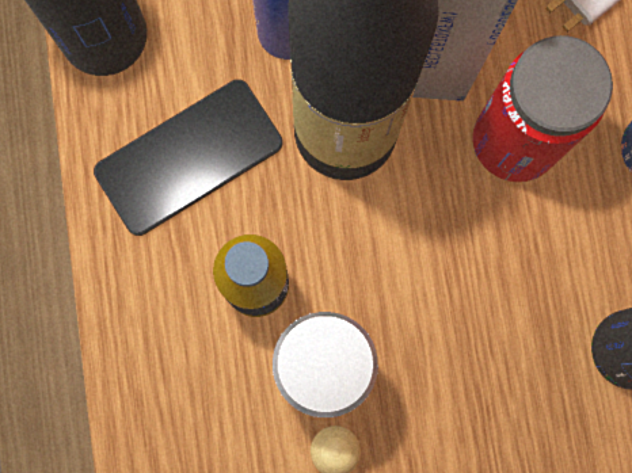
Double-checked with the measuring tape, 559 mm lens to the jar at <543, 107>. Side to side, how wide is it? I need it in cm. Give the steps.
Distance from the camera = 55.9 cm, as given
Opposite edges: (505, 73), (576, 144)
Size in the image = √((576 - 505)² + (144 - 73)²) = 100 px
Focal length ≈ 860 px
True size = distance from the camera · size in the image / focal length = 55.9 · 100 / 860 = 6.5 cm
